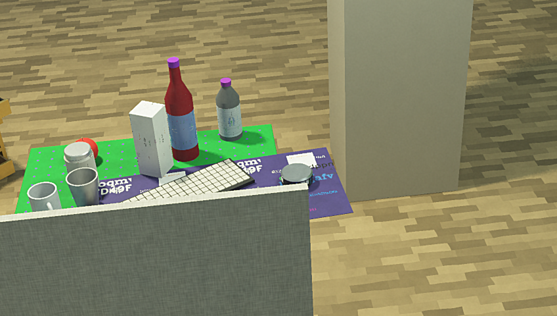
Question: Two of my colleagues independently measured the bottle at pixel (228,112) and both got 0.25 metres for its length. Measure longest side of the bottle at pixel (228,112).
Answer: 0.25 metres

